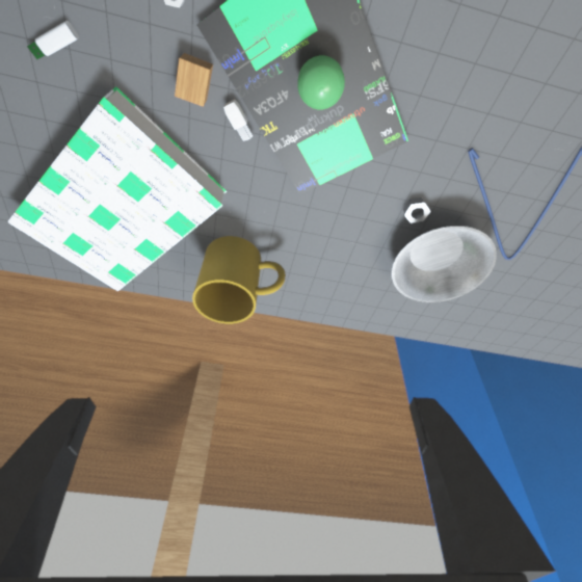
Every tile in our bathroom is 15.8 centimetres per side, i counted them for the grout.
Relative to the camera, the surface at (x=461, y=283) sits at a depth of 51.7 centimetres.
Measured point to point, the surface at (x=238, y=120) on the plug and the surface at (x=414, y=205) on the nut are 22.2 centimetres apart.
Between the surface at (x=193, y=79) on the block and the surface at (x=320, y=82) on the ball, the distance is 12.2 centimetres.
